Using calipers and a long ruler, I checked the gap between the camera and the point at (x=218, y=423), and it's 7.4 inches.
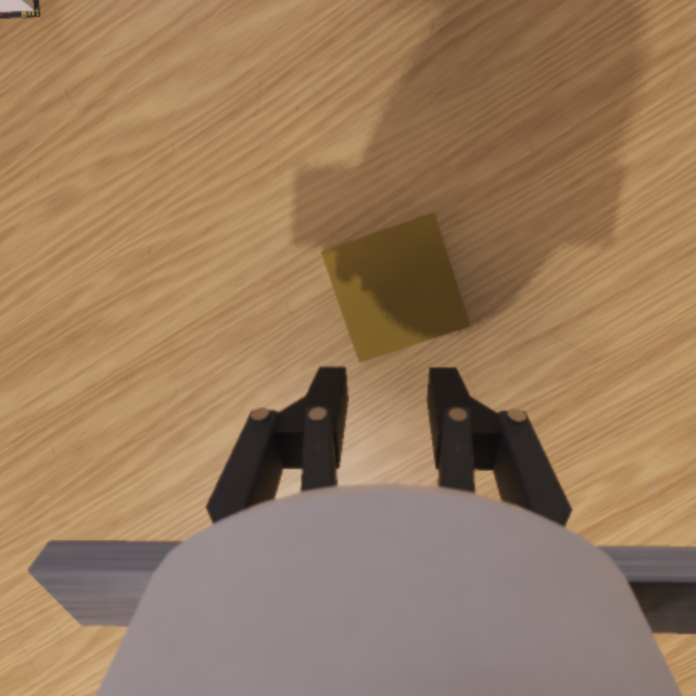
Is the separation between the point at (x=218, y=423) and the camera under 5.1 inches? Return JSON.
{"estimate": false}
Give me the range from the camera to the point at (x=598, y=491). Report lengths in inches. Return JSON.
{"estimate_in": 6.8}
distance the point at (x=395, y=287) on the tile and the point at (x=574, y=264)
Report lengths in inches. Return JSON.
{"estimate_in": 3.2}
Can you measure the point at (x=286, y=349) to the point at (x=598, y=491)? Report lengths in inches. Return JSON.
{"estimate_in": 6.3}
